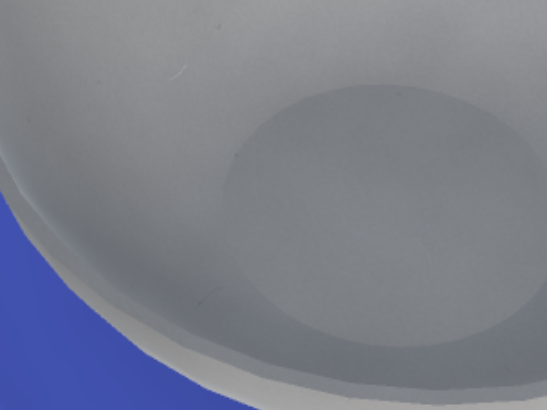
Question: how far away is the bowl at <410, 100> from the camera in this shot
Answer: 536 mm.

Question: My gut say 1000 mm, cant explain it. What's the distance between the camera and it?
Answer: 536 mm.

